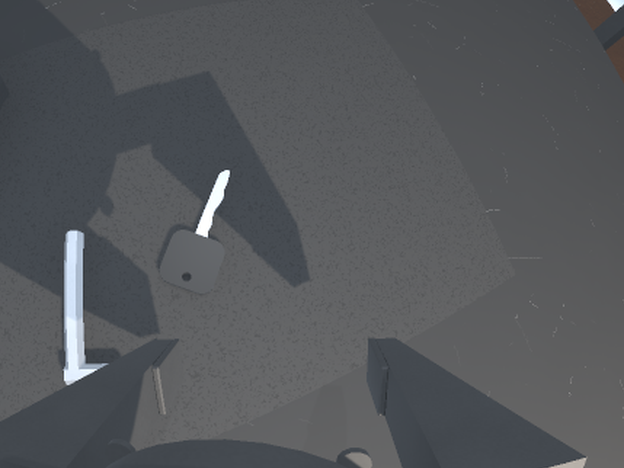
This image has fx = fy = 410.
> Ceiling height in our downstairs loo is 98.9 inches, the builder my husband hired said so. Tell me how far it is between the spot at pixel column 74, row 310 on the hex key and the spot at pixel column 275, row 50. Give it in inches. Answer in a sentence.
From the spot at pixel column 74, row 310 on the hex key to the spot at pixel column 275, row 50 it is 6.8 inches.
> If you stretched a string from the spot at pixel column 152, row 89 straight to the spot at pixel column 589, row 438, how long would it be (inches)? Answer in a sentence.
As the crow flies, the spot at pixel column 152, row 89 to the spot at pixel column 589, row 438 is 13.3 inches.
